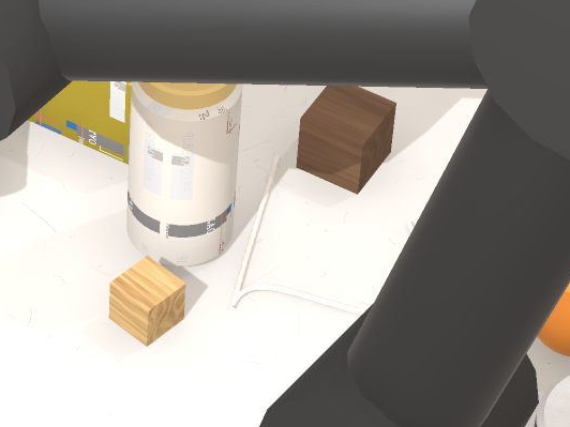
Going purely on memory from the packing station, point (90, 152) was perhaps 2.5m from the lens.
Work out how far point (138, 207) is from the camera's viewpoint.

roughly 2.03m

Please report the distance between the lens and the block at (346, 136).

roughly 2.08m

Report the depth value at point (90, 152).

roughly 2.12m

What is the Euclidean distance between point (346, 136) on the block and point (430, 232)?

roughly 0.48m

